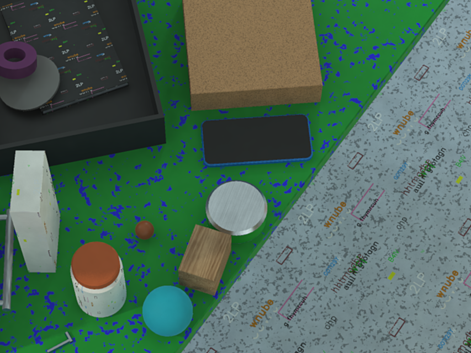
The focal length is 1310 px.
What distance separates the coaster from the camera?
~1.91 m.
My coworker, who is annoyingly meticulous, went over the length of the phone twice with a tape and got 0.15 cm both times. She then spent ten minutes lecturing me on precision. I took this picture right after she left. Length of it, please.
I think there's been a mix-up: it looks like 0.15 m, not 0.15 cm.
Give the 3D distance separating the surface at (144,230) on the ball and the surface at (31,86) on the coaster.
~0.29 m.
